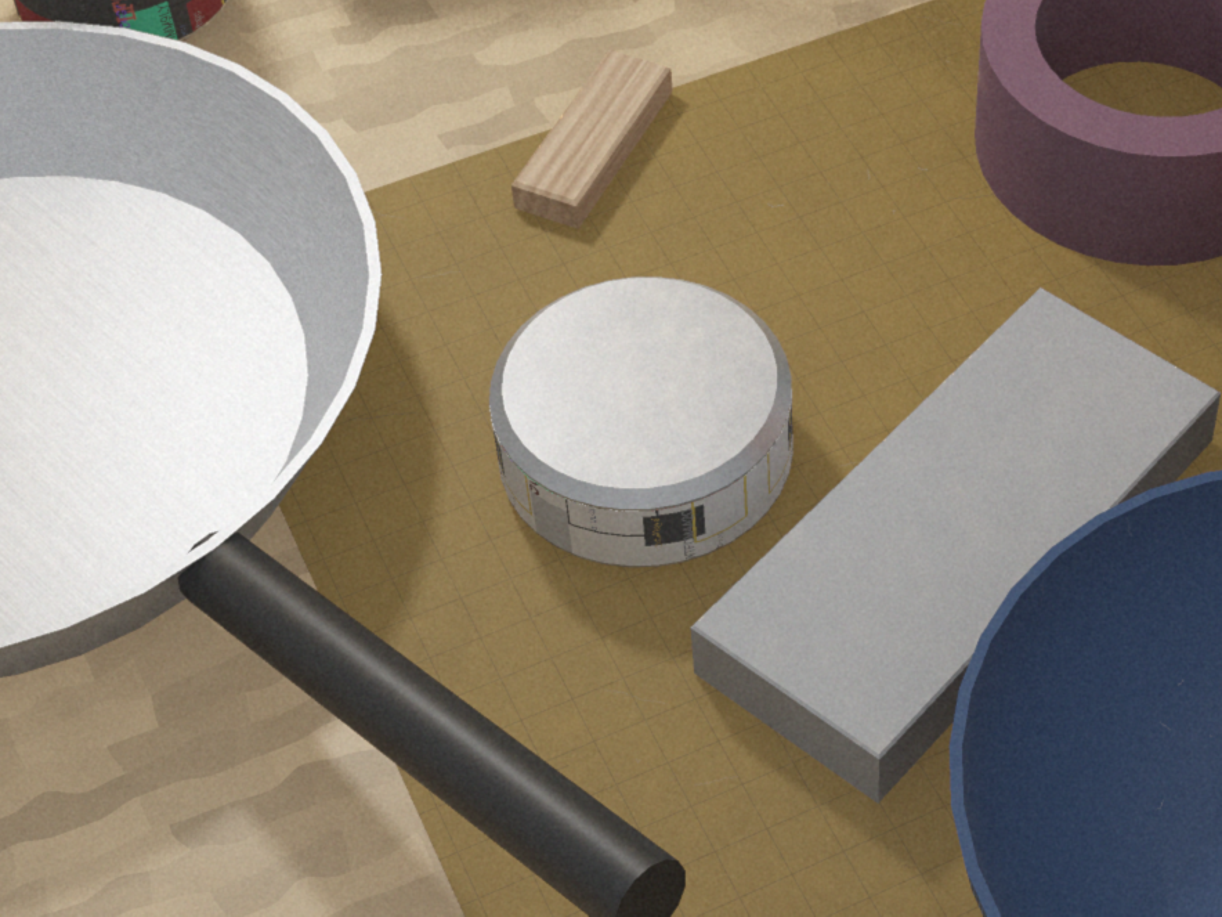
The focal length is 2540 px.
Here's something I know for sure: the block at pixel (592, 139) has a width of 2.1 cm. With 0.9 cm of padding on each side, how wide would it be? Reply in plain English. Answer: That comes to 3.9 cm.
